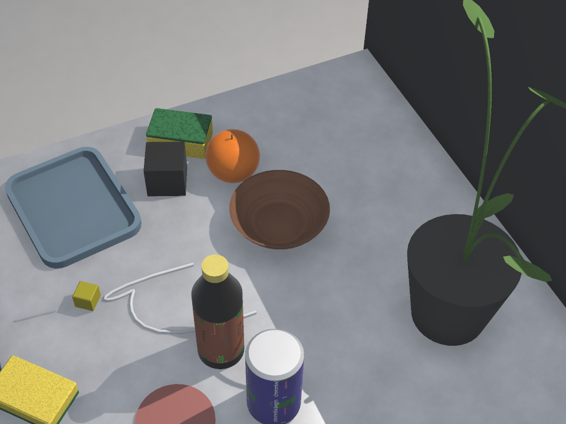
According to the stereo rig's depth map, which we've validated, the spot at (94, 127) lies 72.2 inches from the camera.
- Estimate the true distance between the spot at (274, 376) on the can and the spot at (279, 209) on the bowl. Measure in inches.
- 10.8 inches
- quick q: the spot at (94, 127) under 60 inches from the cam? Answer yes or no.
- no
